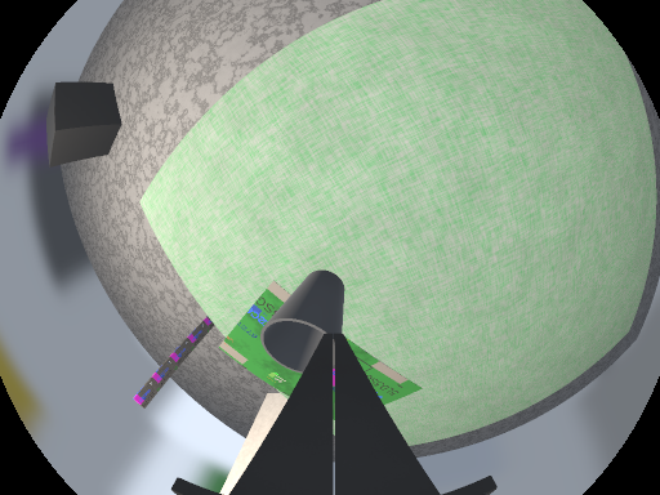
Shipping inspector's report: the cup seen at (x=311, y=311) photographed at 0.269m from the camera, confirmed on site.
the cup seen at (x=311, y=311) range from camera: 0.269m
